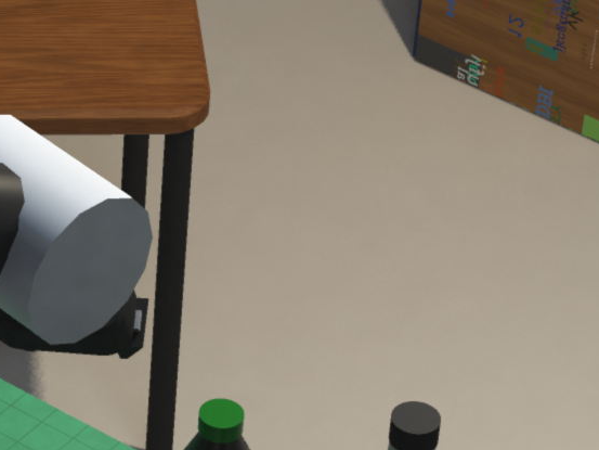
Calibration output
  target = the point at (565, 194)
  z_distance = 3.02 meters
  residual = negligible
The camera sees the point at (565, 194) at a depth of 3.02 meters.
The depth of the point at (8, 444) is 1.87 meters.
